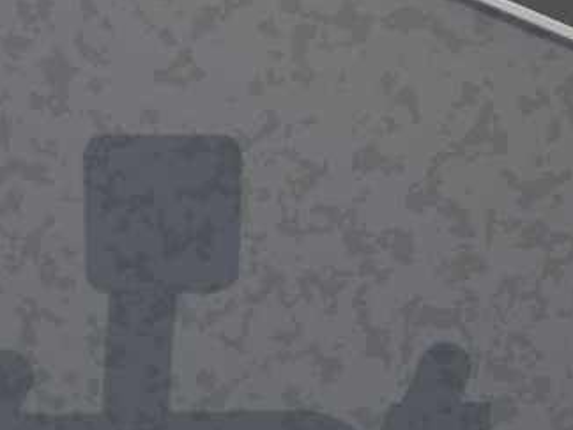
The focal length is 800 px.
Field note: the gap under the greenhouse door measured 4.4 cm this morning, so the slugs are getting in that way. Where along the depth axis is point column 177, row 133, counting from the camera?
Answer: Depth: 18.2 cm.
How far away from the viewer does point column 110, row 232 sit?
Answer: It's roughly 18.7 cm from the lens.
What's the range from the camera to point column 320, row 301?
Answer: Looks like 19.2 cm.
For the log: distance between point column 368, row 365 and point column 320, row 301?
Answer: Somewhere around 2 cm.
